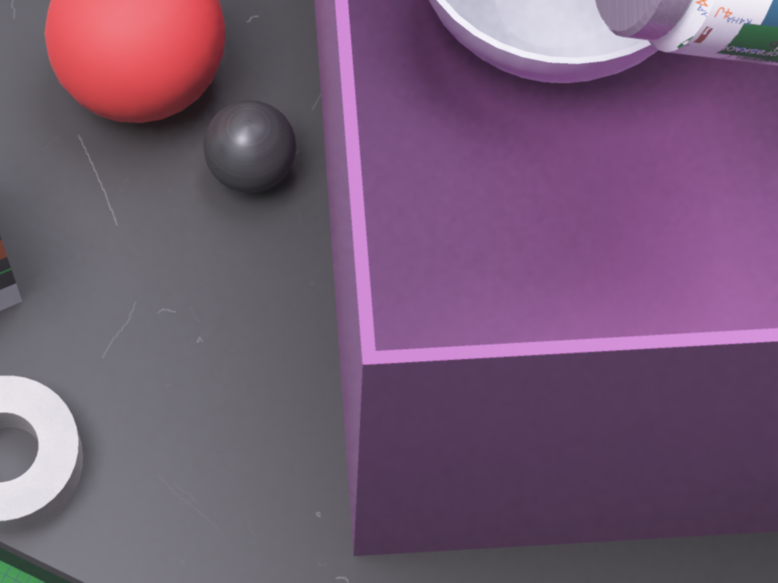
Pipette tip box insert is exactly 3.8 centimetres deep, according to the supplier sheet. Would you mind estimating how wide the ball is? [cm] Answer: 4.2 centimetres.
